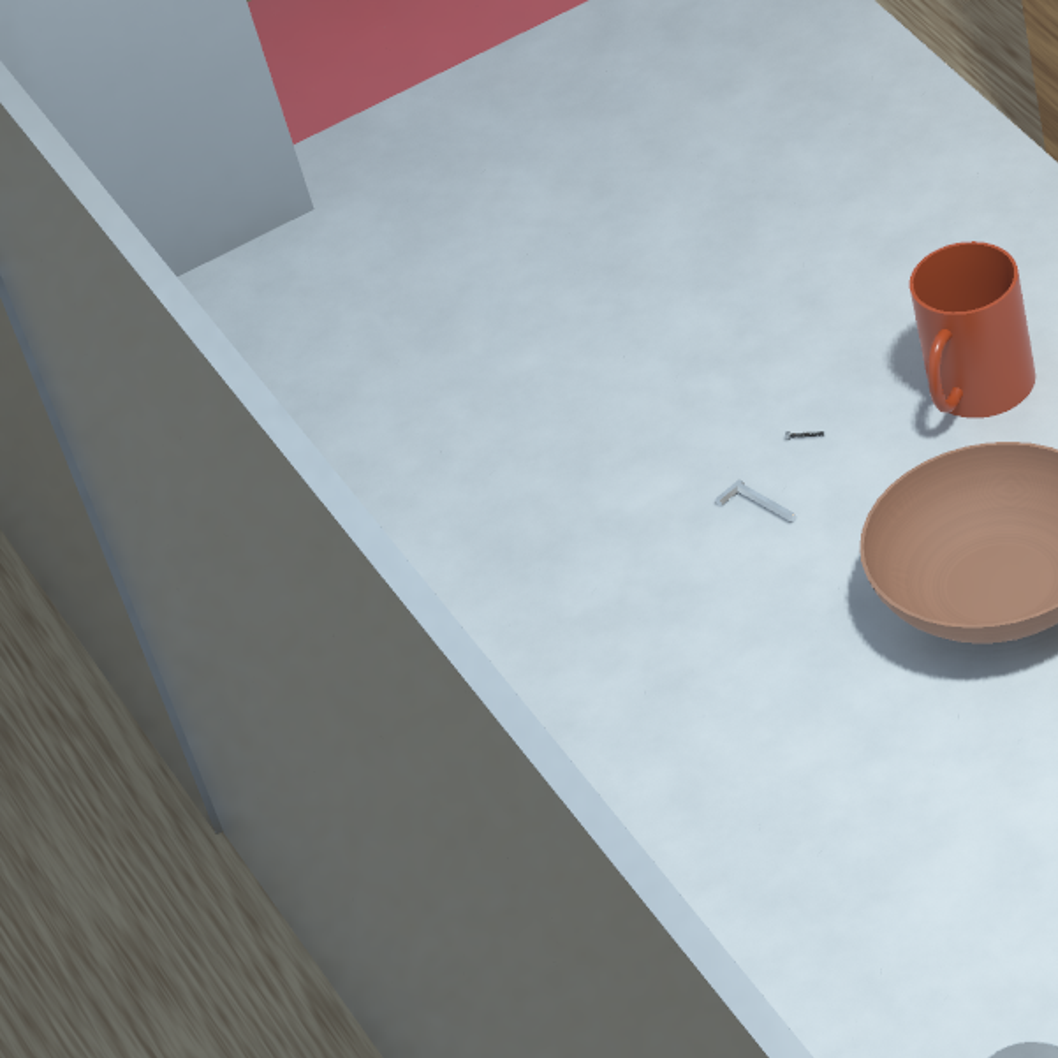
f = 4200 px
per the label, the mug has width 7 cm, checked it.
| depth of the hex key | 280 cm |
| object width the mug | 7 cm |
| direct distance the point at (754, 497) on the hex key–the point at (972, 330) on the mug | 18 cm |
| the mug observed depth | 277 cm |
